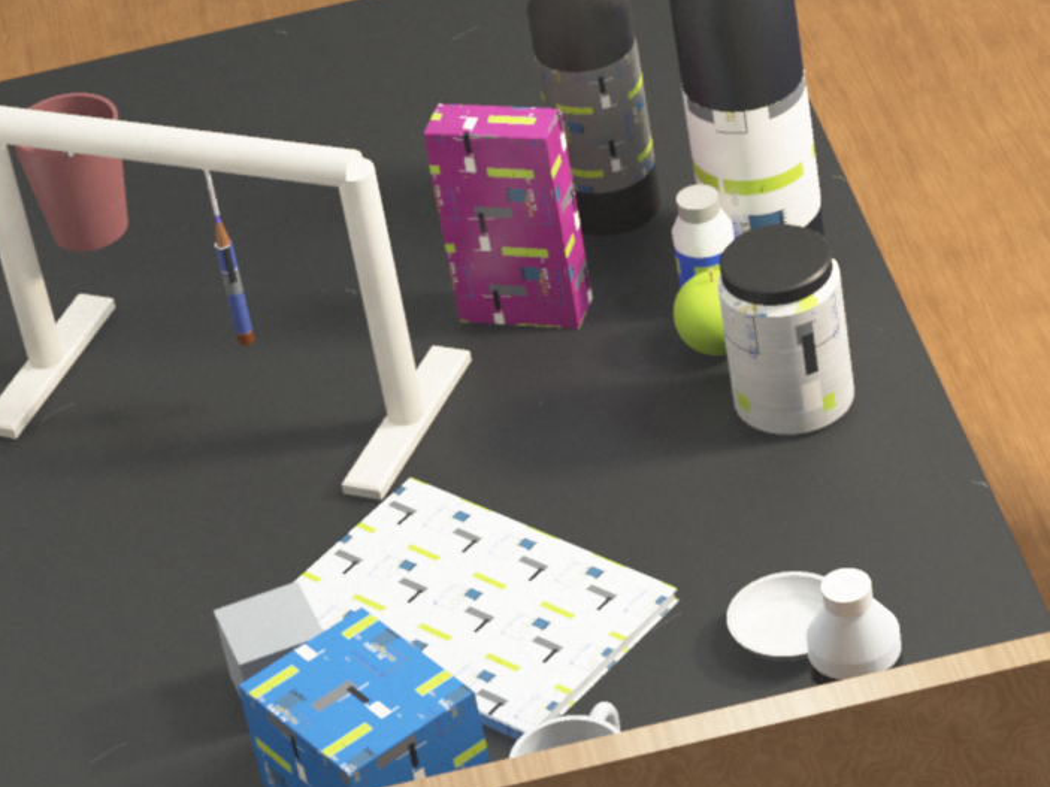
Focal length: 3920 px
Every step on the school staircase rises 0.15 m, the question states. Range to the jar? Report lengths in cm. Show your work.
True span ≈ 8.2 cm
Endpoints: (724, 338), (844, 320)
Span in the image = √((844 - 724)² + (338 - 320)²) = 121 px
Distance from the camera = focal length · true span / span in the image = 3920 · 8.2 / 121 = 265.7 cm
